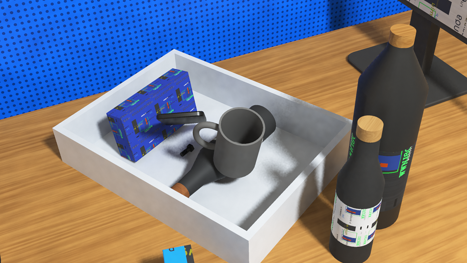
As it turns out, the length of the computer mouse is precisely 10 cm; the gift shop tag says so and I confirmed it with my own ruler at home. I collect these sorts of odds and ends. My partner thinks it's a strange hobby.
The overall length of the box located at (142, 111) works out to 17 cm.
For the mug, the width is 10 cm.
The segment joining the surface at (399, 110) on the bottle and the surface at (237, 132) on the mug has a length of 27 cm.
